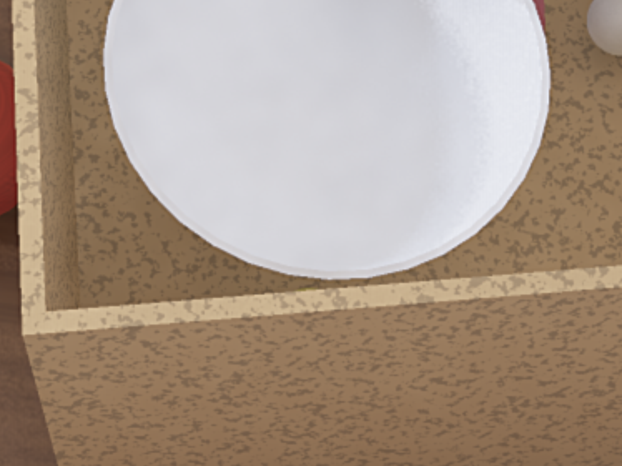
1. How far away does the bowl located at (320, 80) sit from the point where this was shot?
around 0.81 meters
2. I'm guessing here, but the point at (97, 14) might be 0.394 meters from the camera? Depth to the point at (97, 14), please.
around 0.94 meters
